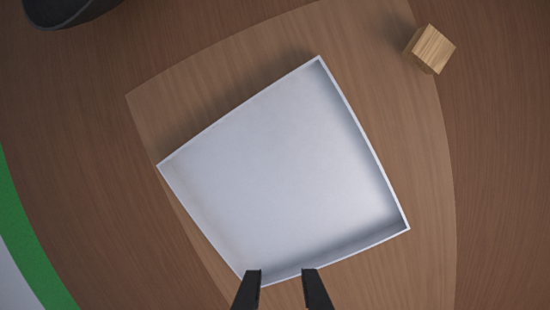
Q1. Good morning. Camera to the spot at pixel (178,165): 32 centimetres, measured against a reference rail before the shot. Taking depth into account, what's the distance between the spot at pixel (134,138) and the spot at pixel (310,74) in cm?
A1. ~24.7 cm.

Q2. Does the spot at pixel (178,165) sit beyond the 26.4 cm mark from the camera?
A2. Yes.

